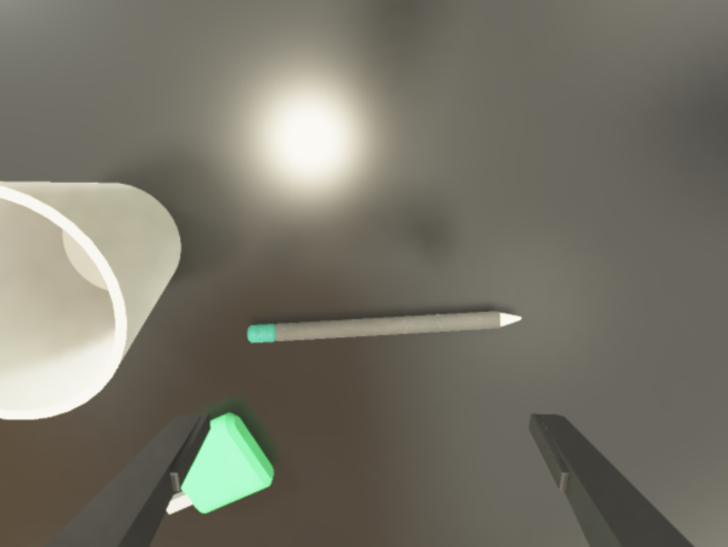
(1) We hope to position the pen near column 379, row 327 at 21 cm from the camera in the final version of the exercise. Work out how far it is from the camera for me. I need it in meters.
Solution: Around 0.212m.
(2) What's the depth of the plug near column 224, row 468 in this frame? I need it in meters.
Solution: It's roughly 0.228m from the lens.
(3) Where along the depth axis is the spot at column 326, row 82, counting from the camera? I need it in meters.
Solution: Looks like 0.187m.
